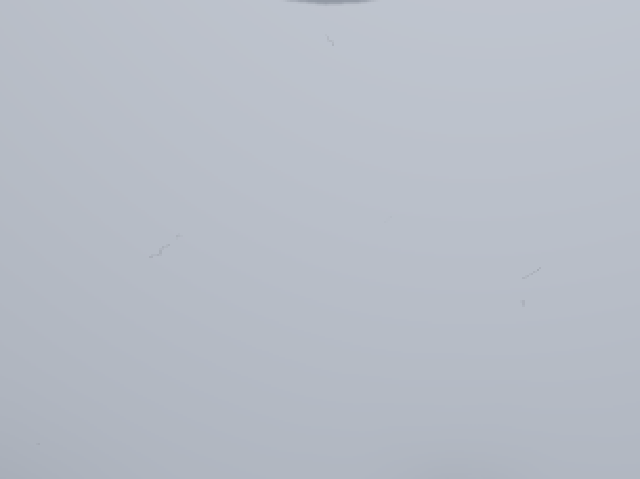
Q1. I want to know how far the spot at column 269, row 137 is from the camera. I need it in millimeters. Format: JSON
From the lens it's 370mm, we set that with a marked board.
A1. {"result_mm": 370}

